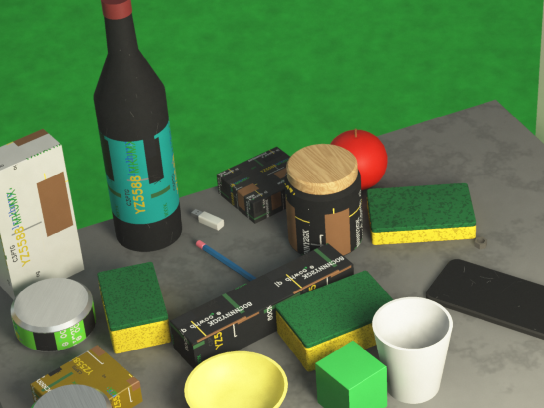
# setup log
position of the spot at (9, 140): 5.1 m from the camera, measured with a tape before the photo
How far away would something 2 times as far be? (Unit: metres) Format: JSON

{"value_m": 10.2}

